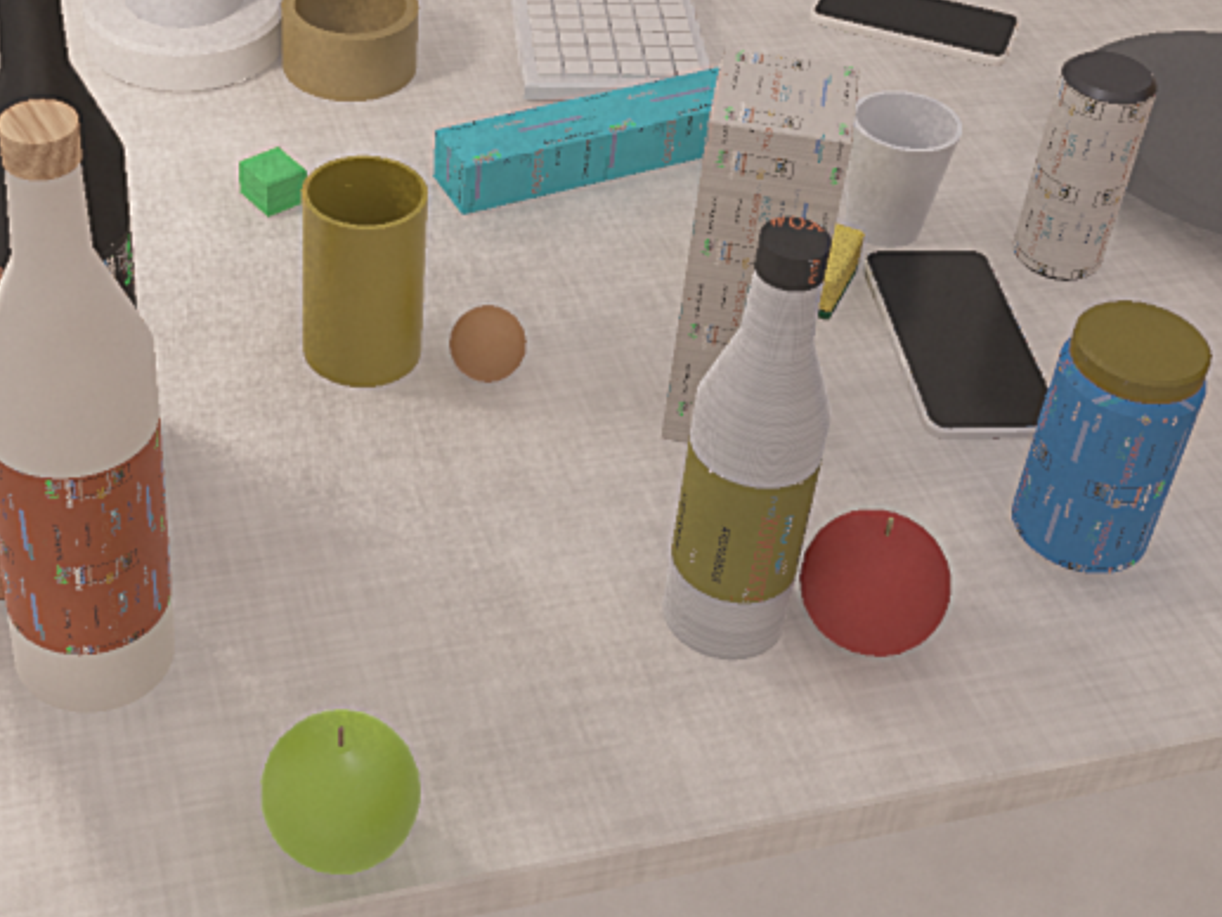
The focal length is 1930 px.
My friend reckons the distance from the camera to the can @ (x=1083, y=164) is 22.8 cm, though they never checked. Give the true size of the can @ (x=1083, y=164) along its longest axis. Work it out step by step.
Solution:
Depth ≈ 112.5 cm
Endpoints: (1047, 274), (1117, 54)
Size in pixels = sqrt((1117 - 1047)^2 + (274 - 54)^2) = 231 px
True size = depth * size in pixels / focal length = 112.5 * 231 / 1930 = 13.5 cm
